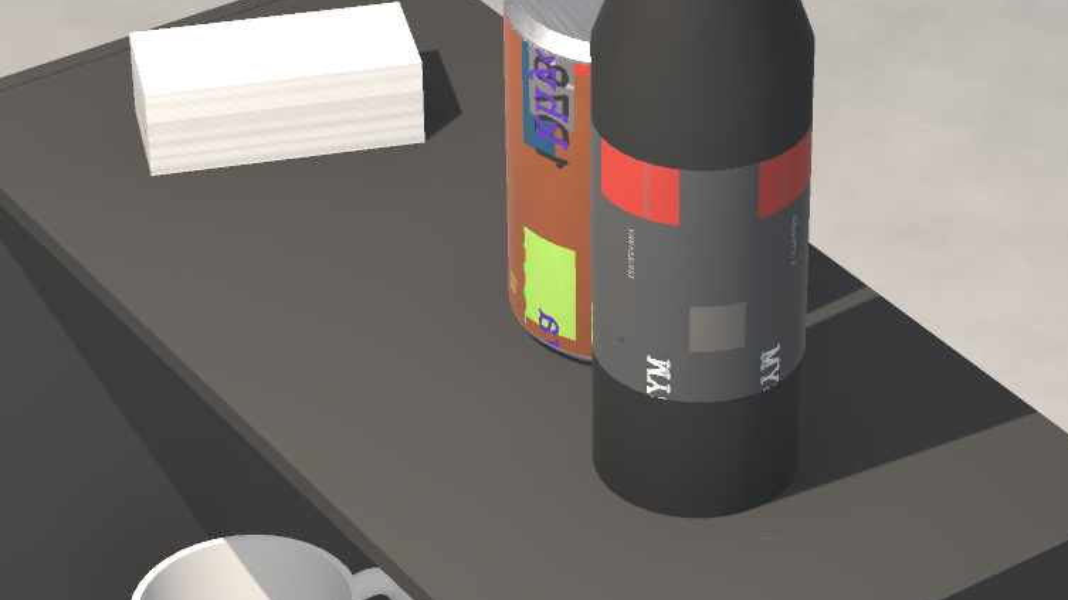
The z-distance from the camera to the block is 118 cm.
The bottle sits 97.3 cm from the camera.
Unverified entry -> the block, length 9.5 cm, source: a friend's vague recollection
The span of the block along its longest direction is 9.2 cm.
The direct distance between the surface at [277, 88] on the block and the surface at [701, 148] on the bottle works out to 24.9 cm.
